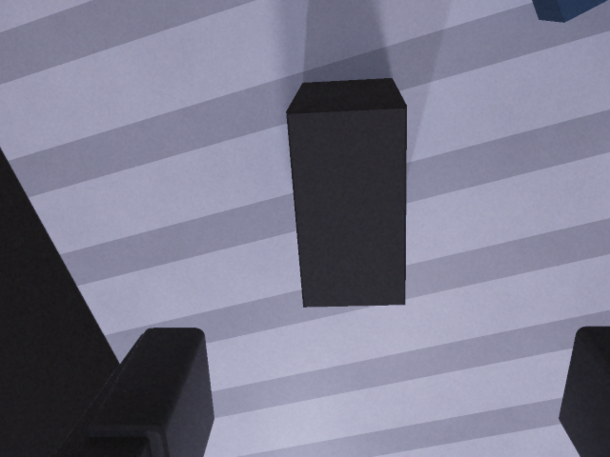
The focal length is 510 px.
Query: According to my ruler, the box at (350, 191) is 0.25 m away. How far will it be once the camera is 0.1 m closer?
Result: 0.15 m.
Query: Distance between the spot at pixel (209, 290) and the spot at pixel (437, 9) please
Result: Roughly 0.25 m.
